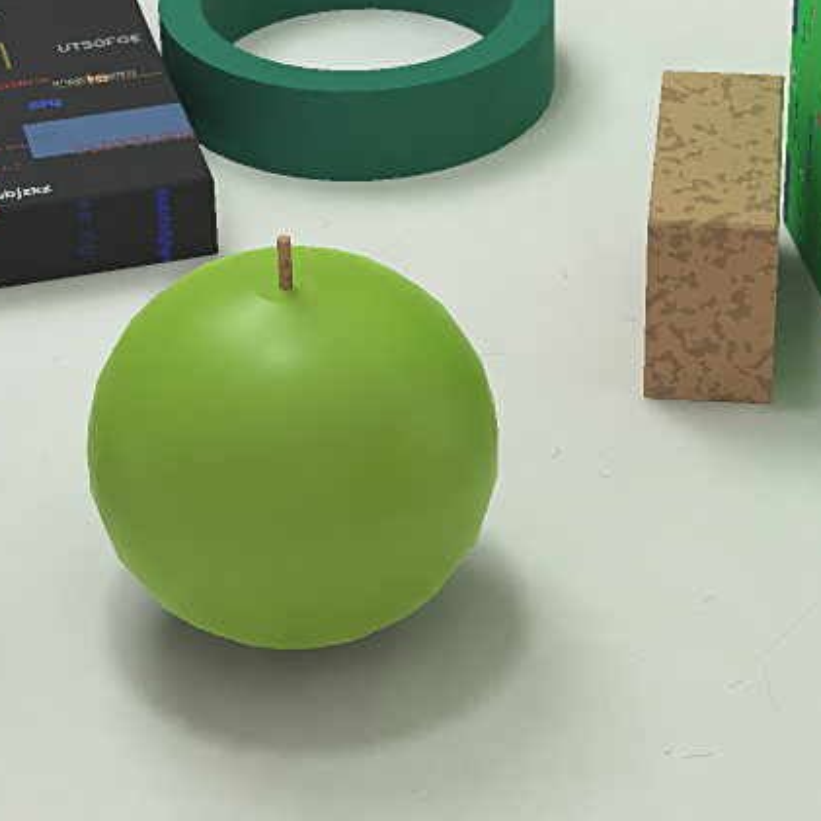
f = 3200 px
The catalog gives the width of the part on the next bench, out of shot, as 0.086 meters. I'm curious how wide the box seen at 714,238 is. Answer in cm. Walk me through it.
Depth ≈ 64.6 cm
Edges: (647, 234), (776, 239)
Span in the image = √((776 − 647)² + (239 − 234)²) = 129 px
Real span = depth × span in the image ÷ focal length = 64.6 × 129 ÷ 3200 = 2.6 cm
